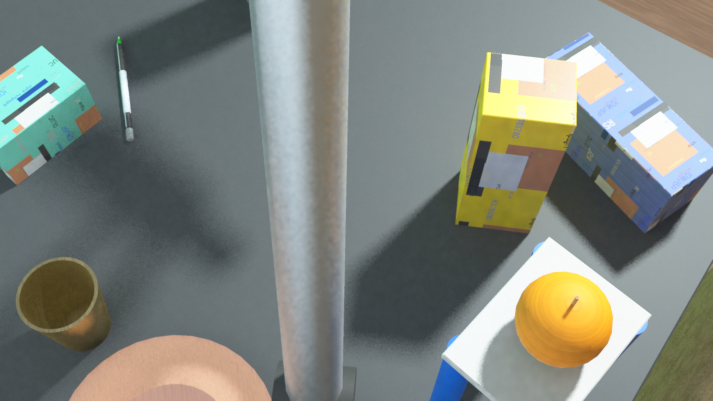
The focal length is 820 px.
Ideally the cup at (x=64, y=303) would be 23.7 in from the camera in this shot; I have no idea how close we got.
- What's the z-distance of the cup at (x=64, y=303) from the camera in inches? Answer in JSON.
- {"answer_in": 30.4}
